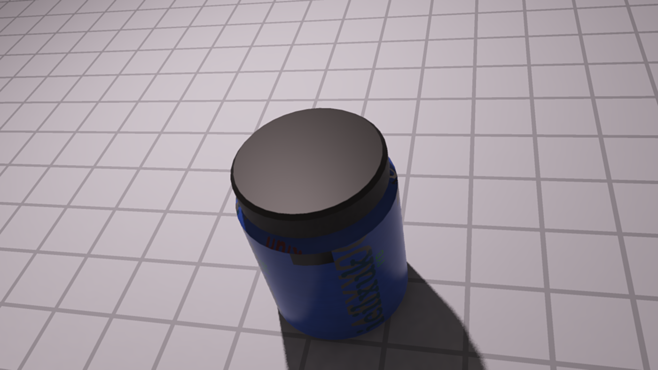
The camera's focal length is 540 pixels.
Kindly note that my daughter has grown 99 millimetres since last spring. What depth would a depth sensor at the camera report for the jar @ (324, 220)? Seen from the camera, the jar @ (324, 220) lies at a depth of 211 millimetres.
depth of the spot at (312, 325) In camera coordinates, the spot at (312, 325) has a depth of 267 millimetres.
